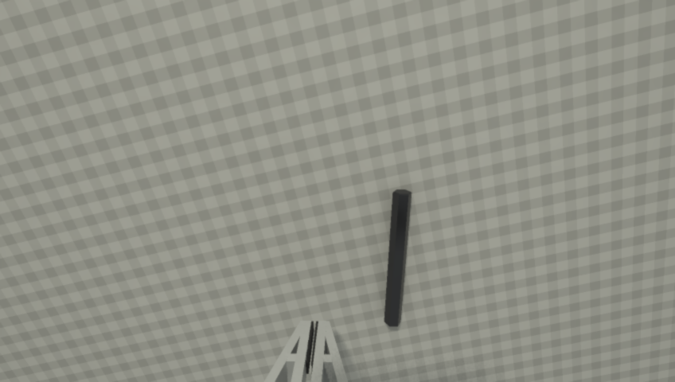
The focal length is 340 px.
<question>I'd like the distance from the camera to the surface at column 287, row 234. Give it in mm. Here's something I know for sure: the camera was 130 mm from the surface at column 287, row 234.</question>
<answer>130</answer>
